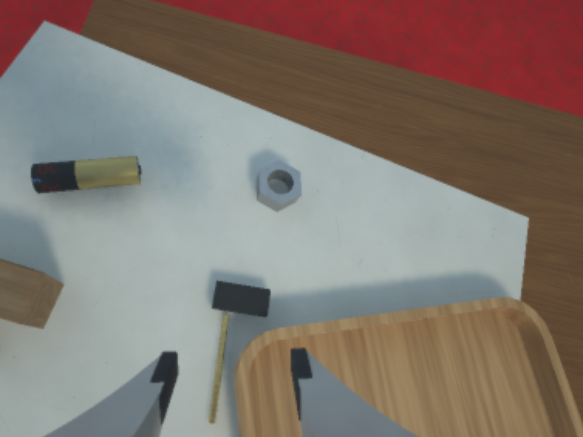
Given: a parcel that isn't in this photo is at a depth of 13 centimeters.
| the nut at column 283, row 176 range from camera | 32 centimeters |
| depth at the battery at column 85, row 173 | 26 centimeters |
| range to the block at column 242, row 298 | 27 centimeters |
